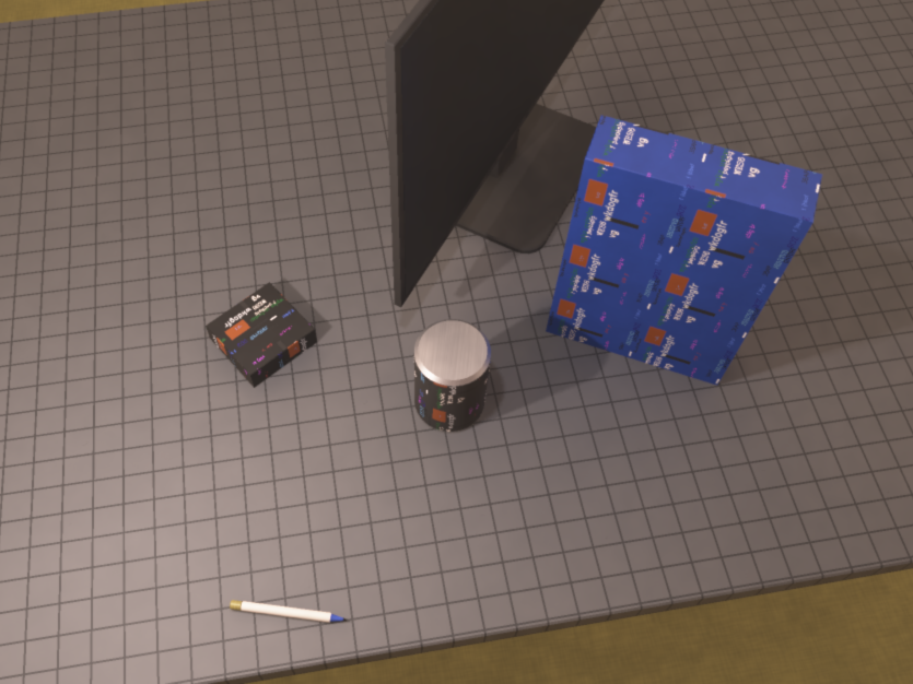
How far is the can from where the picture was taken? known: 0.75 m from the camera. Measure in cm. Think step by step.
Depth = 75.0 cm (your figure)
No estimate is needed, so the answer is 75.0 cm.
